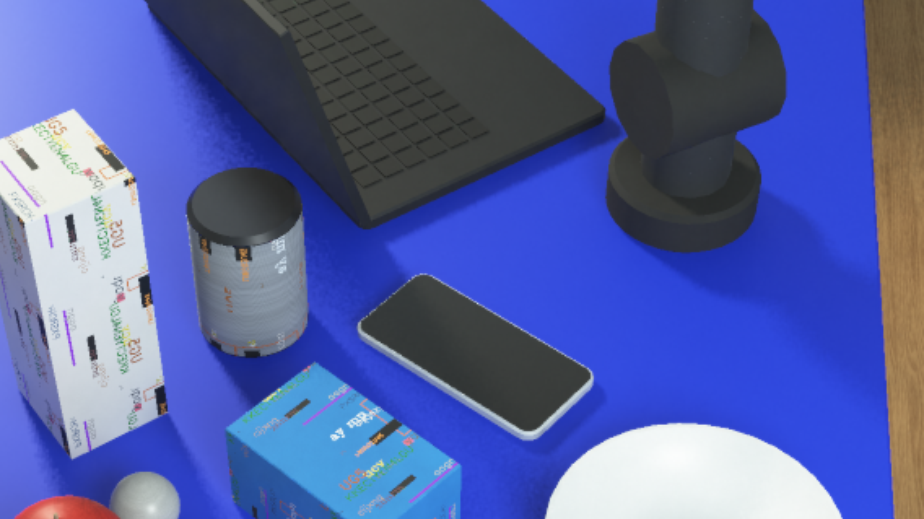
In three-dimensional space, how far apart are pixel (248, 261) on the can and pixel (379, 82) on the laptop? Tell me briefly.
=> About 0.3 m, straight-line.
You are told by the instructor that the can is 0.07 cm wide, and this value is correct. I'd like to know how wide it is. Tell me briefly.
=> That 0.07 cm doesn't fit this picture. I'd estimate 0.07 m.
